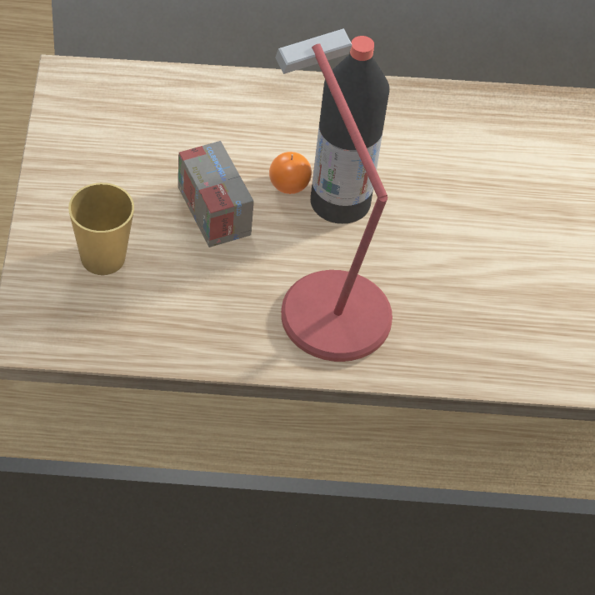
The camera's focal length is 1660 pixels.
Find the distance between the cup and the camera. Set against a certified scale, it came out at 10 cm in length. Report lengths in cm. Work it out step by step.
Real span = 10.0 cm (as stated)
Edges: (101, 182), (101, 274)
Span in the image = 274 - 182 = 92 px
Distance from the camera = focal length × real span / span in the image = 1660 × 10.0 / 92 = 180.4 cm
